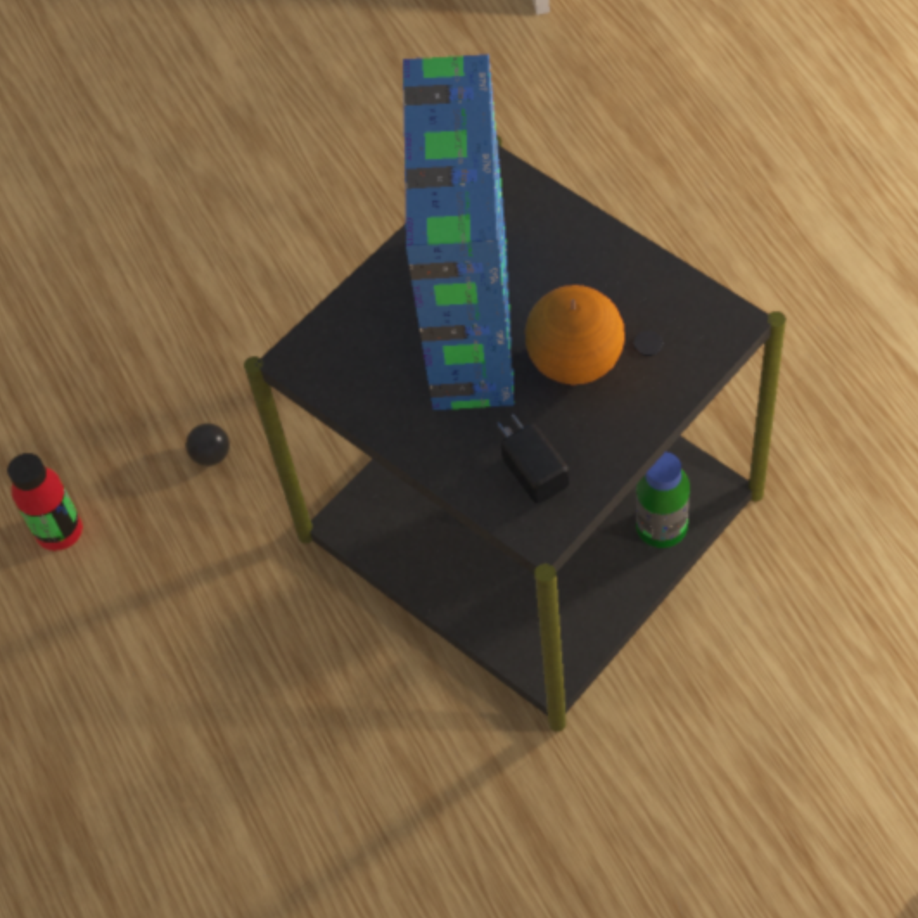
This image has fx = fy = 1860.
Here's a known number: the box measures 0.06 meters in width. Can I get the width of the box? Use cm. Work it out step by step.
Physical size = 6.0 cm (from the question)
No estimate is needed, so the answer is 6.0 cm.
